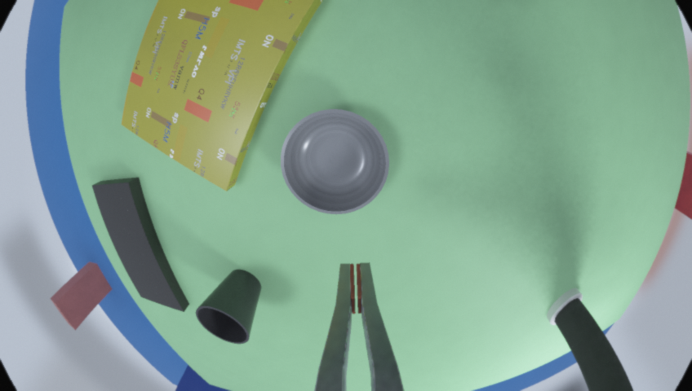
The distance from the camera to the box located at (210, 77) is 17.9 cm.
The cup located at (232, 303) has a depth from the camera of 22.8 cm.
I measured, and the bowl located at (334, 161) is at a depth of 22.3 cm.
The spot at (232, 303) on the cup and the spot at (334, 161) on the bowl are 19.3 cm apart.
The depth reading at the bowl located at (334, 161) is 22.3 cm.
